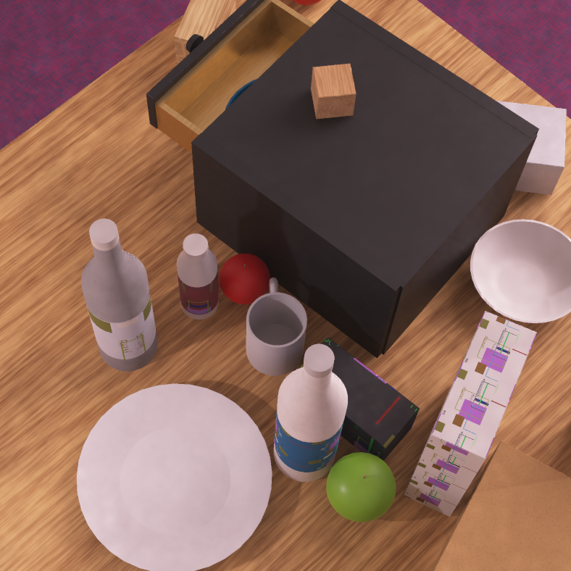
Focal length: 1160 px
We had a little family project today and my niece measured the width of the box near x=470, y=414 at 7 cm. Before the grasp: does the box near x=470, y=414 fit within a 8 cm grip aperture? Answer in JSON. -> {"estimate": true}
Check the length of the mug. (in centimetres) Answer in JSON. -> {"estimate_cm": 14}
